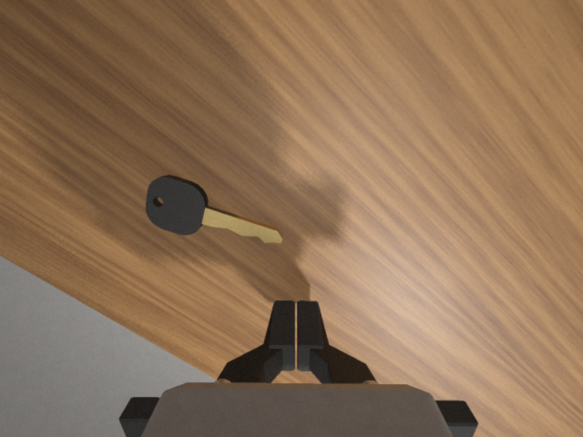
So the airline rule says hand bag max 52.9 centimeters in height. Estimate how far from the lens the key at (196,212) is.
I'd estimate 9.5 centimeters.

